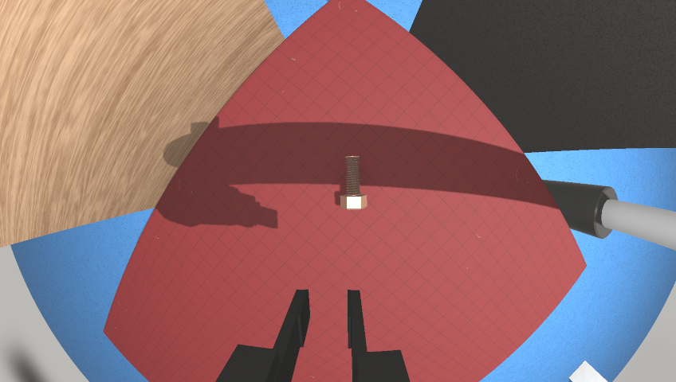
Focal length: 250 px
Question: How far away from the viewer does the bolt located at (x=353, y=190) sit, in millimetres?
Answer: 266 millimetres

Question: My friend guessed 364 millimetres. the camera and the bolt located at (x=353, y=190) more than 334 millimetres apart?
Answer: No

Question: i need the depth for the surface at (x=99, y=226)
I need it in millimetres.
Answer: 1176 millimetres

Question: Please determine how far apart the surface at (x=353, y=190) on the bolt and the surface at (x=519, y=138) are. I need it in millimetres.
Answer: 794 millimetres

